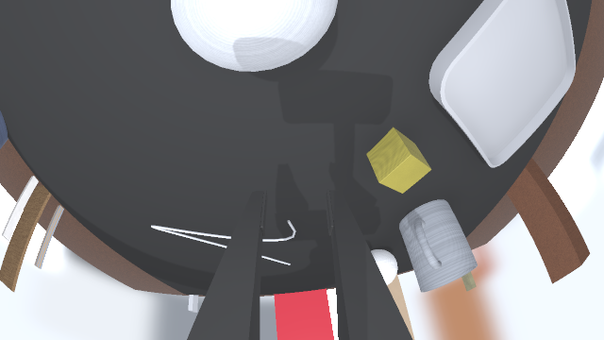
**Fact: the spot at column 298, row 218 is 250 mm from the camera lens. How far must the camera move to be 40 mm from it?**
210 mm

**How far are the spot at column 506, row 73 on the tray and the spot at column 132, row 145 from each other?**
roughly 333 mm

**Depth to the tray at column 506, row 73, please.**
roughly 128 mm

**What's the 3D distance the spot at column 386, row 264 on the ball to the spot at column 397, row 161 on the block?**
roughly 223 mm

